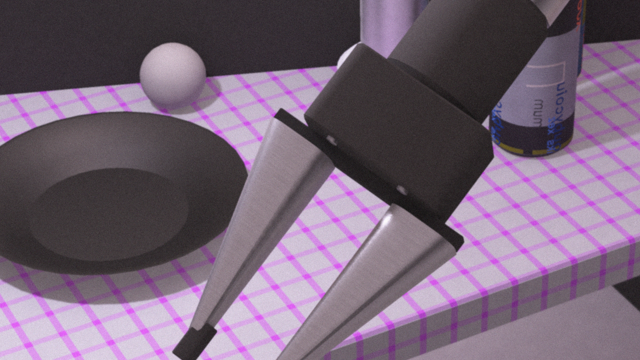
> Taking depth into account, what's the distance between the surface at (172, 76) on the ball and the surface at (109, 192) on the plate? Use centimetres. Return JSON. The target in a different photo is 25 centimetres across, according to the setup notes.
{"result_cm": 9.8}
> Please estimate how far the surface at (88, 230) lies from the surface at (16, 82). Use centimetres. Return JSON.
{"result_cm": 17.2}
